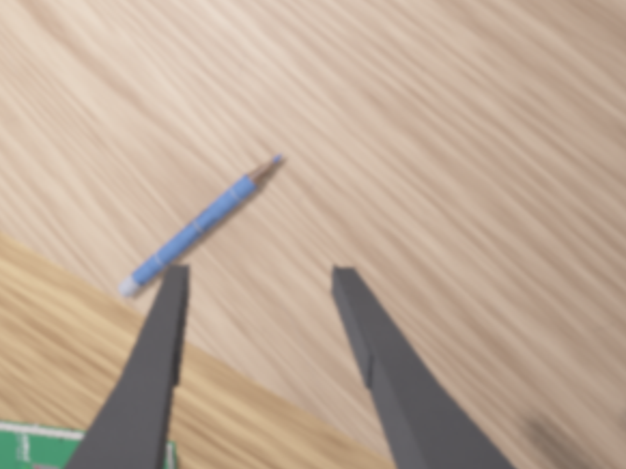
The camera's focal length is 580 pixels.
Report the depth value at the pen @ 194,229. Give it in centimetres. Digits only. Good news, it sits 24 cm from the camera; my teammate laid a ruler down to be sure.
24

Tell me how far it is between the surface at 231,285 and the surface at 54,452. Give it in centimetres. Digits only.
11.4

